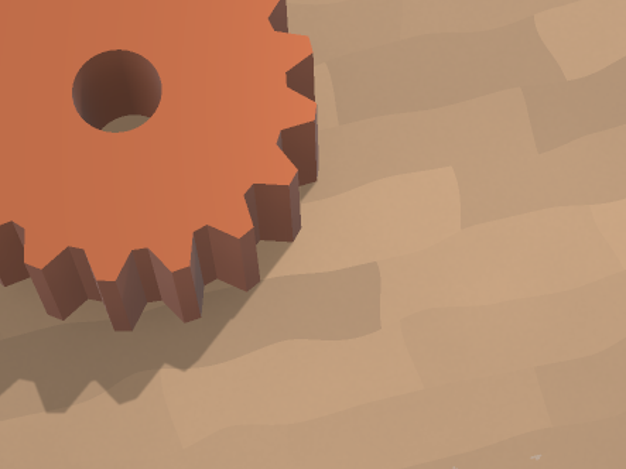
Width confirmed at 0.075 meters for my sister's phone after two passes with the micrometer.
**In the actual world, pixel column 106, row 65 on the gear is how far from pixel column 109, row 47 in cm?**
approx. 0.5 cm

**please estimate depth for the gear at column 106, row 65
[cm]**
approx. 30.5 cm

